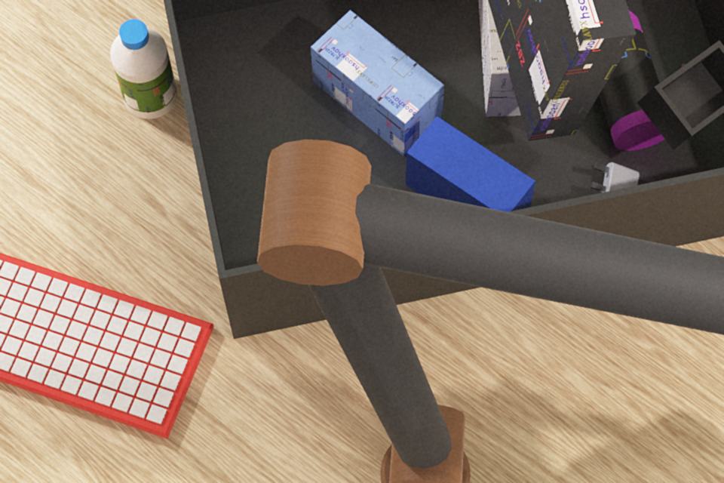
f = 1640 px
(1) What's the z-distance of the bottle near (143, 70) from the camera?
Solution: 1.74 m from the camera.
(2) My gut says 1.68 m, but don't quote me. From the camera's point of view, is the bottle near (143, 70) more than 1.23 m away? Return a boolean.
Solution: true
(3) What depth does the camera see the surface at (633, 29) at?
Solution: 1.53 m, roughly.
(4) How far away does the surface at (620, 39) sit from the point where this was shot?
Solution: Maybe 1.53 m.
